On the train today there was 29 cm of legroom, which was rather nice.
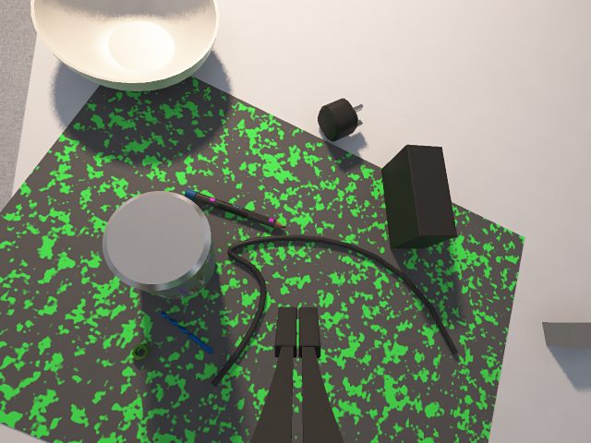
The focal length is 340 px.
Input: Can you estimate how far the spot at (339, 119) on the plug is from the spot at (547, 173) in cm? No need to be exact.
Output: 32
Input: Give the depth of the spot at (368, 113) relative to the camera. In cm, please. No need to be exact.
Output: 44
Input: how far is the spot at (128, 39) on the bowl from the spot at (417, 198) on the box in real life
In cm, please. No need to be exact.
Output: 38
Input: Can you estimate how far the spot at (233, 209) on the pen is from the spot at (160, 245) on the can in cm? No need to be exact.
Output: 13
